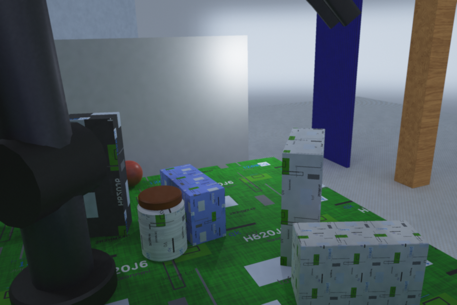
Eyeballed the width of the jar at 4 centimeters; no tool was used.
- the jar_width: 7 centimeters
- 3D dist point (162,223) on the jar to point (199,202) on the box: 8 centimeters
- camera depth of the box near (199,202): 62 centimeters
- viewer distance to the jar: 57 centimeters
